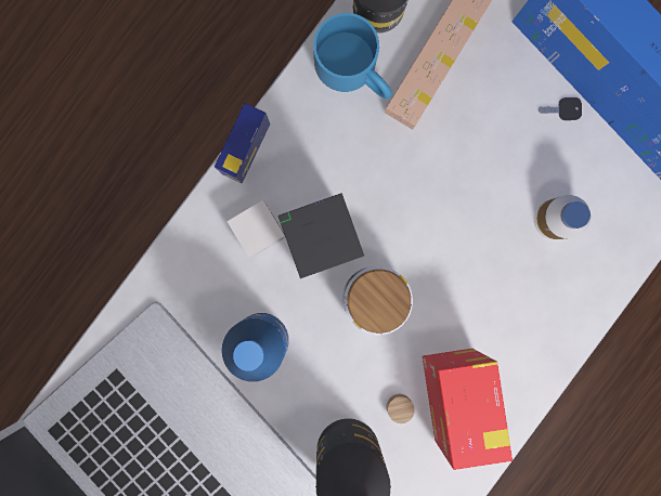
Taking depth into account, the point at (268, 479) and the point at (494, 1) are 64.3 cm apart.
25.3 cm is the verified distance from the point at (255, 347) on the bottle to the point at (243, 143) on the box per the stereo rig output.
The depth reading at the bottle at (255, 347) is 92.6 cm.
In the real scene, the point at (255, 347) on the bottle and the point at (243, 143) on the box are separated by 25.3 cm, point to point.
